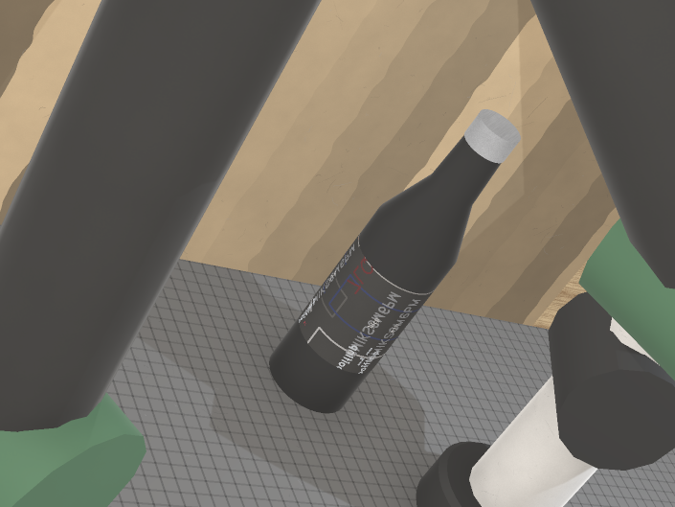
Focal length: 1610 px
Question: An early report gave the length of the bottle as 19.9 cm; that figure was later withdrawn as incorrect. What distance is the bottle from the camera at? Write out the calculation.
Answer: Actual size ≈ 23.6 cm
Edges: (290, 398), (507, 119)
Size in the image = √((507 − 290)² + (398 − 119)²) = 353 px
Distance = focal length × actual size ÷ size in the image = 1610 × 23.6 ÷ 353 = 107.6 cm
